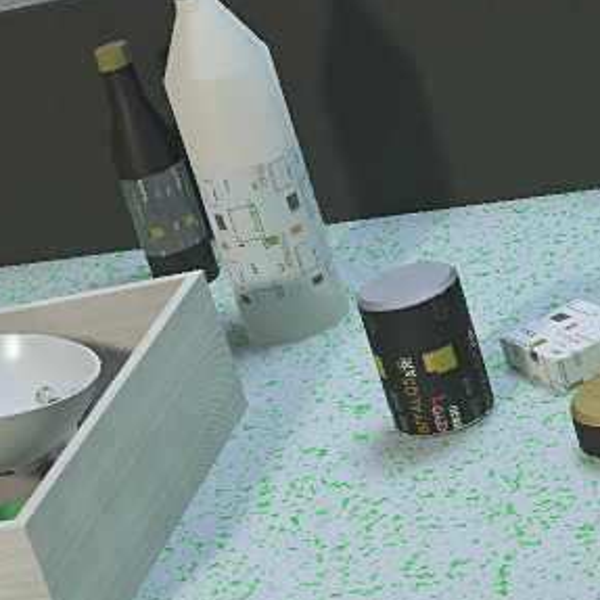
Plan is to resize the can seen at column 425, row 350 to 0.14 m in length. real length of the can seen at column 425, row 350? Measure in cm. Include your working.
Distance ≈ 172.0 cm
Opposite edges: (400, 266), (451, 434)
Size in pixels = √((451 - 400)² + (434 - 266)²) = 176 px
Focal length ≈ 2400 px
True size = distance × size in pixels / focal length = 172.0 × 176 / 2400 = 12.6 cm
